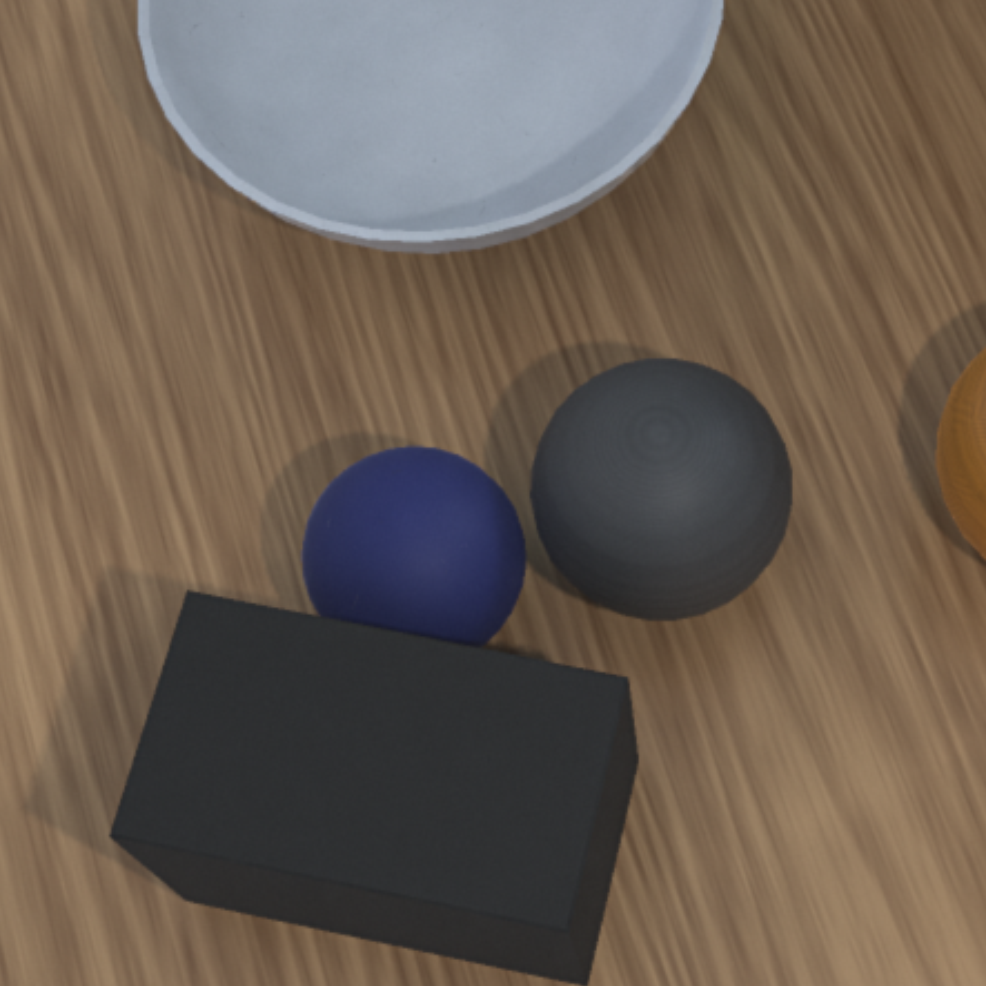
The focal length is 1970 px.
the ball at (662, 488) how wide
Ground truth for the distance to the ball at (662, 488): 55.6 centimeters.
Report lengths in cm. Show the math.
Depth ≈ 55.6 cm, as given
Edge pixels: (530, 489), (791, 489)
Apparent size = 791 - 530 = 261 px
Physical size = depth · apparent size / focal length = 55.6 · 261 / 1970 = 7.4 cm
